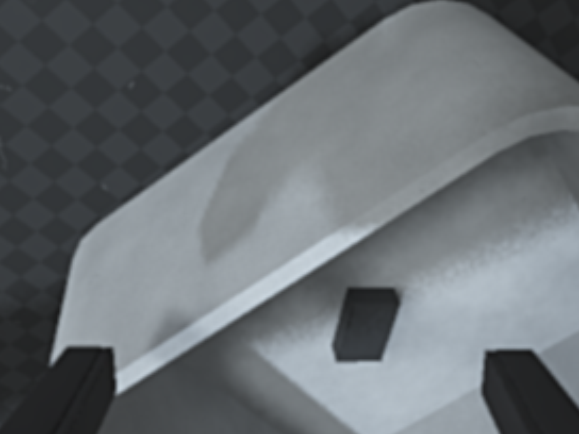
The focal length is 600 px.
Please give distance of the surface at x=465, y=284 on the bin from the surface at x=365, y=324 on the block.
Roughly 5 centimeters
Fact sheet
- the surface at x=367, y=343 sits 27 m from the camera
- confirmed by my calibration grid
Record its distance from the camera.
27 m can't be right. It looks like about 26.9 centimeters.
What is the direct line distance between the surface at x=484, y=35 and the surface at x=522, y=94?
Roughly 3.7 centimeters
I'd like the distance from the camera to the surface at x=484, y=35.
Roughly 16.8 centimeters
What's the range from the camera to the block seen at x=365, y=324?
Roughly 26.2 centimeters
